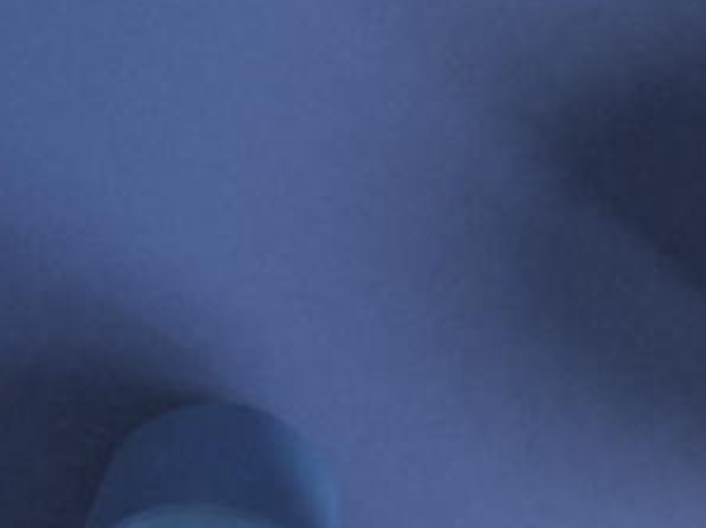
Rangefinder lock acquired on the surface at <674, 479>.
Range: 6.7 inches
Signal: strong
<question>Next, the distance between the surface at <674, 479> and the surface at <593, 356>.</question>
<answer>1 inch</answer>
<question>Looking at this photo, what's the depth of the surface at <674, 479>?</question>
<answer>6.7 inches</answer>
